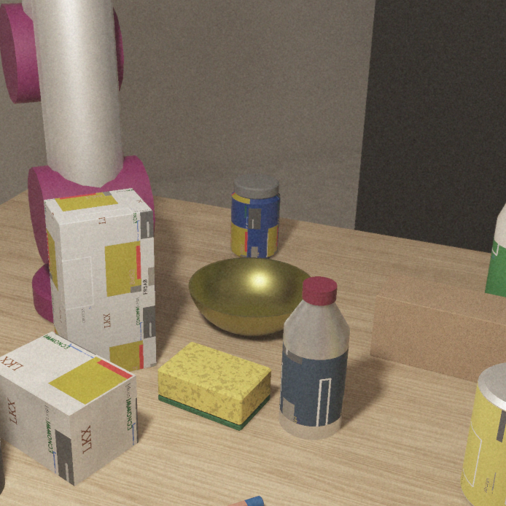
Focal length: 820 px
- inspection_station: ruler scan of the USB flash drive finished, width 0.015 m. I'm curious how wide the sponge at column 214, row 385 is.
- Roughly 0.066 m.
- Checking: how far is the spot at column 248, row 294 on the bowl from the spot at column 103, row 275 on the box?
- 0.241 m or so.
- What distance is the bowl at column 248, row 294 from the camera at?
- About 0.978 m.
